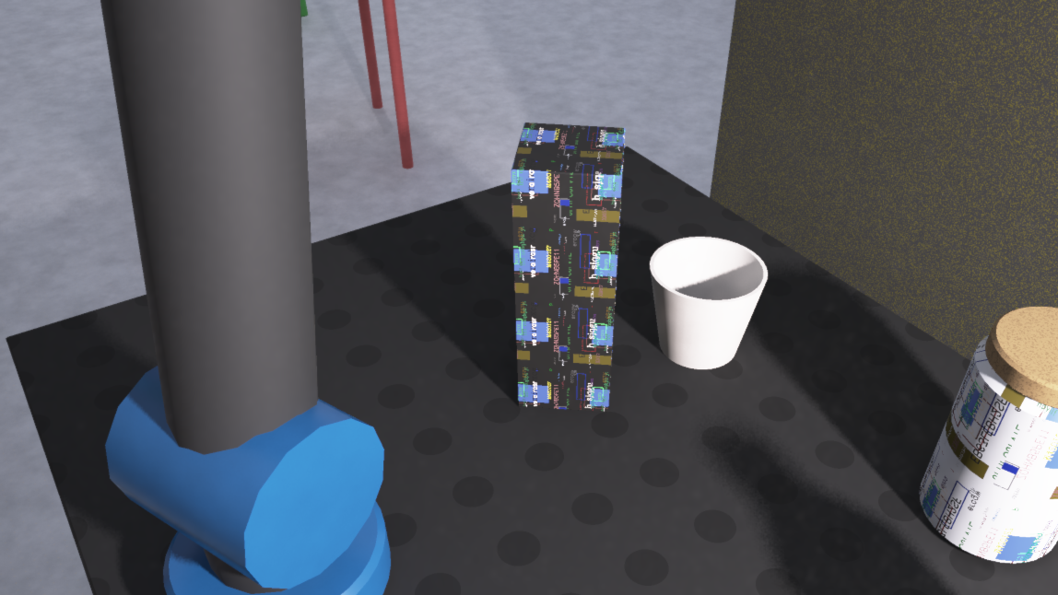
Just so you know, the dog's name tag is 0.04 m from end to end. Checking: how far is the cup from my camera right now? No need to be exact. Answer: 0.71 m
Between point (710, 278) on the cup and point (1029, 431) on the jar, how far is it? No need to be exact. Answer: 0.29 m
